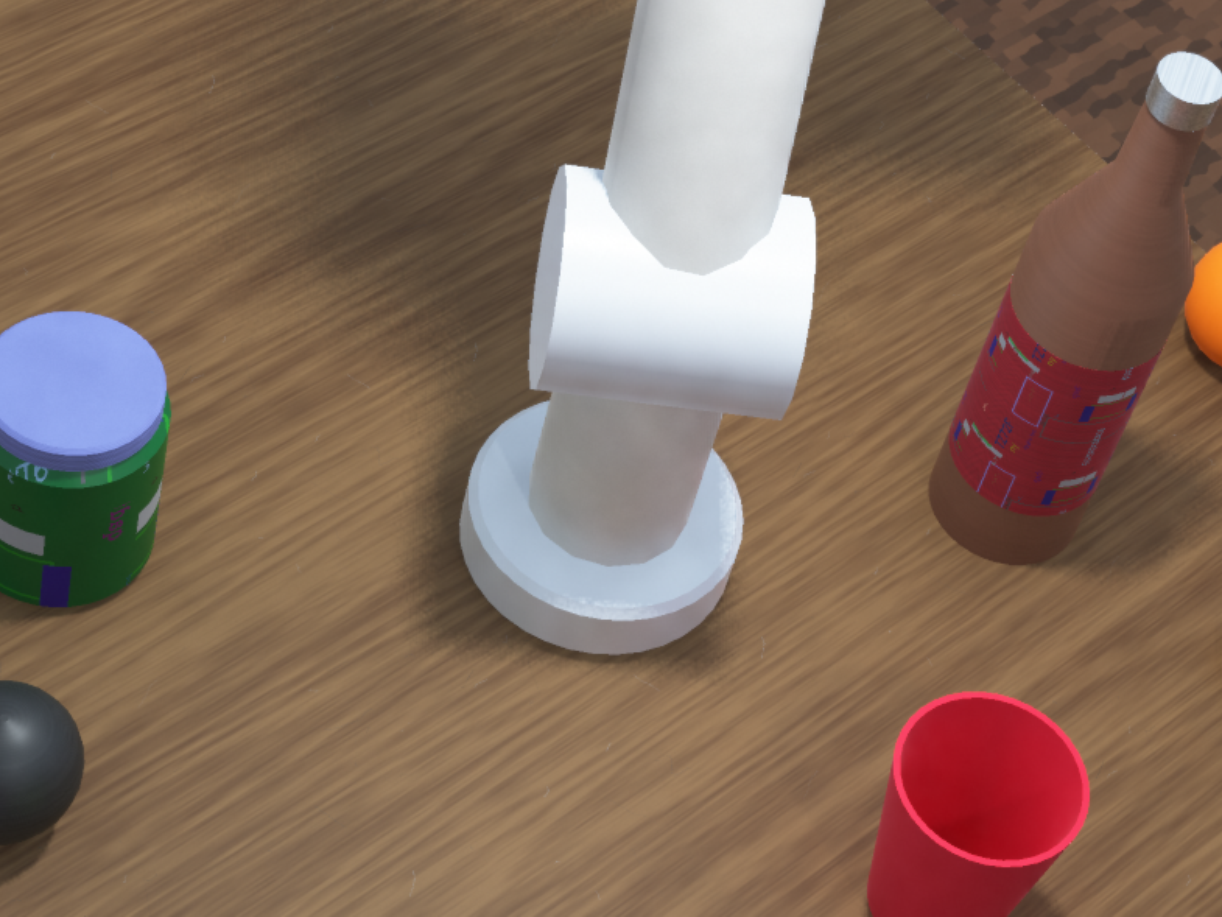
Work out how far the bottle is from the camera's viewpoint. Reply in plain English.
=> The bottle is at a depth of 1.48 m.
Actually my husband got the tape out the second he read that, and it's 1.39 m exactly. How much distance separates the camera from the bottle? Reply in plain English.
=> The scene depth at the bottle is 1.39 m.
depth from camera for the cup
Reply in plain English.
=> The cup sits 1.38 m from the camera.
